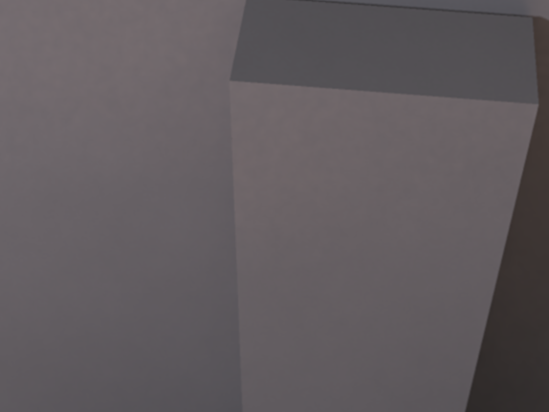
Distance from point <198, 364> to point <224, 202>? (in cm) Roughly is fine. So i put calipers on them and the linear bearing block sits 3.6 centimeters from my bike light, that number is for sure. Approximately 7 centimeters
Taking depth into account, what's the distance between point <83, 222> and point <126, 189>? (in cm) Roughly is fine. Approximately 2 centimeters
